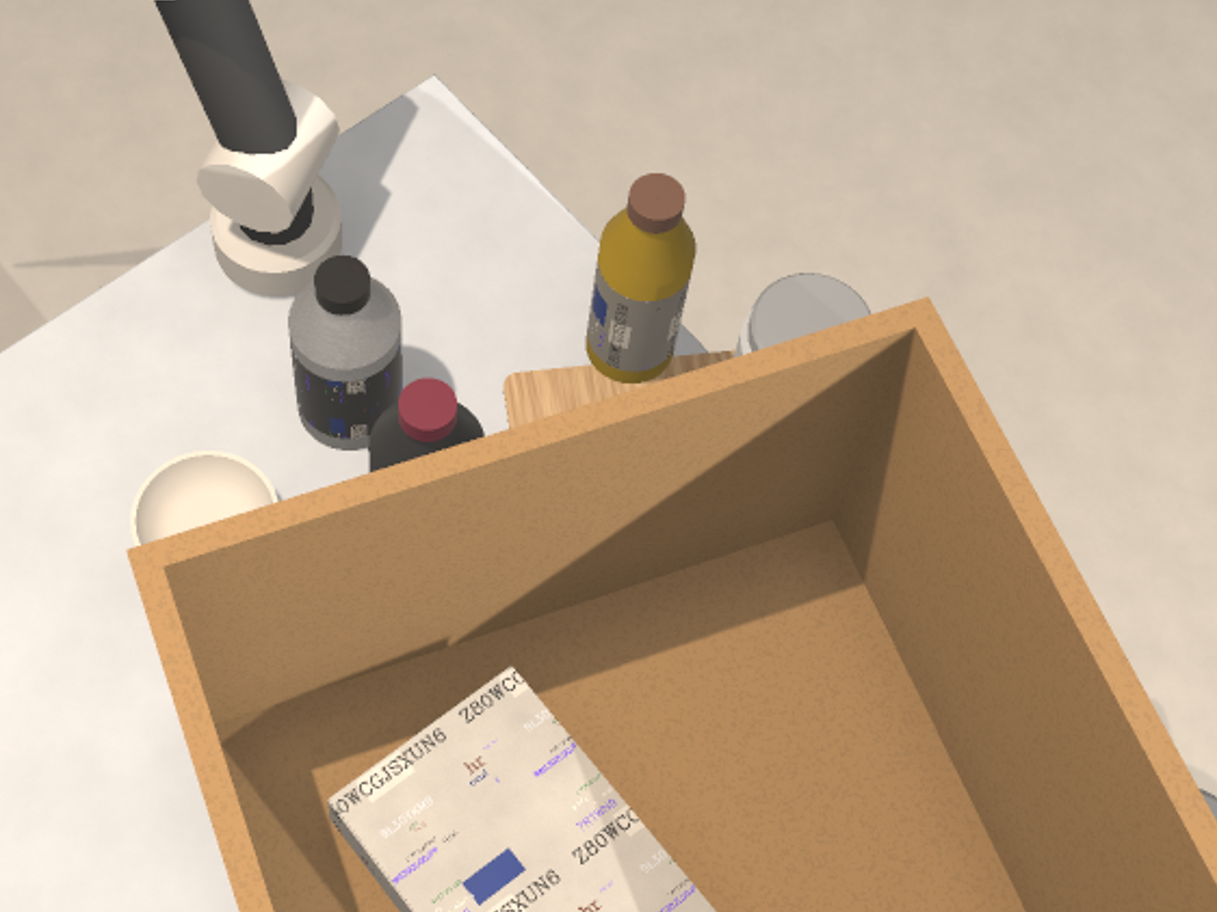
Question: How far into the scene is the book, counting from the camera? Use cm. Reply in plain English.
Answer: Approximately 103.1 cm.

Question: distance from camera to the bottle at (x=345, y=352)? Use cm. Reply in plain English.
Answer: Around 108.8 cm.

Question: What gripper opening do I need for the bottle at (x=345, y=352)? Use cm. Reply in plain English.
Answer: Something like 6 cm.

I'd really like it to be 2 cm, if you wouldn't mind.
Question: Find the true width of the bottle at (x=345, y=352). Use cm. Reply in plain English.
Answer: Around 6 cm, I'd say.

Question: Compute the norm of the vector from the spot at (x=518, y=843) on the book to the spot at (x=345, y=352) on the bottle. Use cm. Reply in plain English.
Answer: About 27.6 cm, straight-line.

